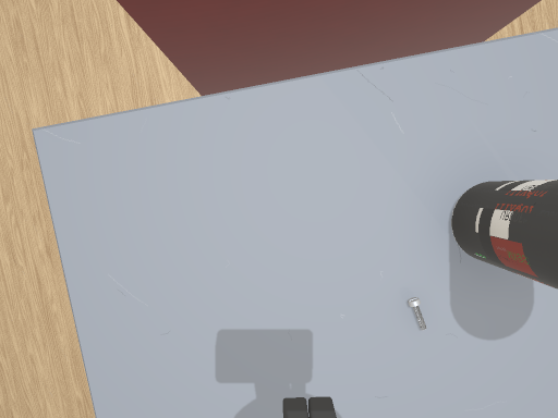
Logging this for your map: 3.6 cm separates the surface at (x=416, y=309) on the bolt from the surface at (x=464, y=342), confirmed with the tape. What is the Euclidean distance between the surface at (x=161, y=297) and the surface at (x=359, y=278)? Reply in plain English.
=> It comes to 11.3 cm.
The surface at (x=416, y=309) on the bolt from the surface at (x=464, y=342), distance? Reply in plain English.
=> The answer is 3.6 cm.
